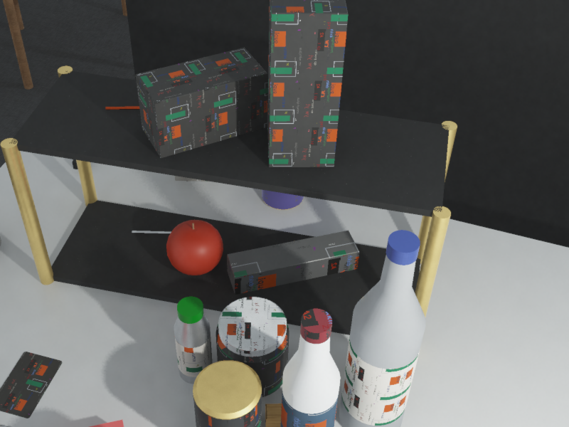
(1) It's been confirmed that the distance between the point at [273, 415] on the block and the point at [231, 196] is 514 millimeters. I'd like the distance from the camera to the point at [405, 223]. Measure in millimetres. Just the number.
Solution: 1462
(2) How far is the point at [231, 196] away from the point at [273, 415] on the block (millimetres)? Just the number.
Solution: 514
